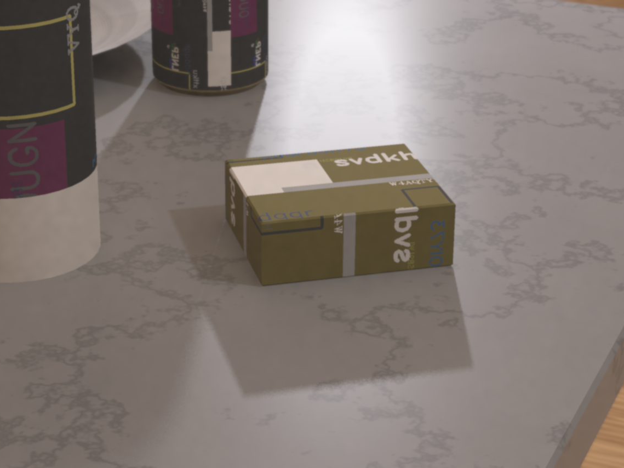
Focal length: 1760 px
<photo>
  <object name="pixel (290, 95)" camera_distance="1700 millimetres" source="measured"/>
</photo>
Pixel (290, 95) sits 1700 millimetres from the camera.
